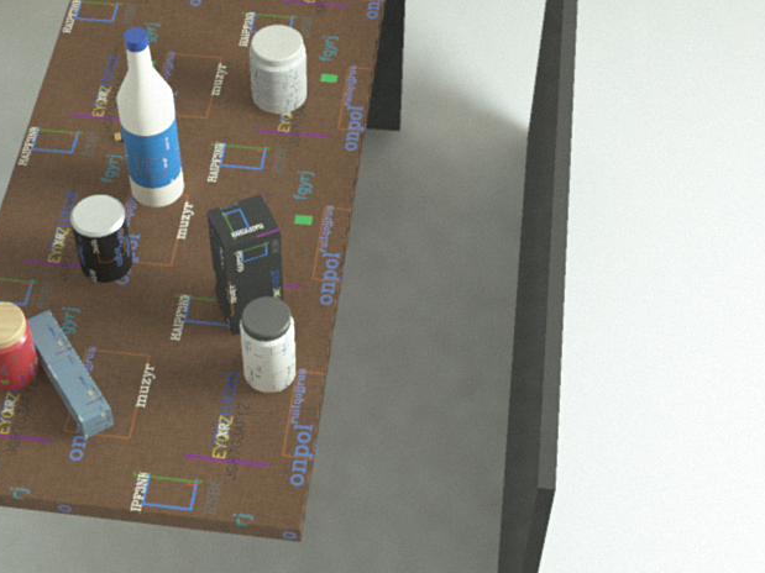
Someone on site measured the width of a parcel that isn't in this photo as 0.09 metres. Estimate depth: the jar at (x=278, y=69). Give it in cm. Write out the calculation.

True span ~ 8.0 cm
Edges: (251, 69), (305, 69)
Span in pixels = 305 - 251 = 54 px
Focal length ~ 1550 px
Distance = focal length * true span / span in pixels = 1550 * 8.0 / 54 = 229.6 cm
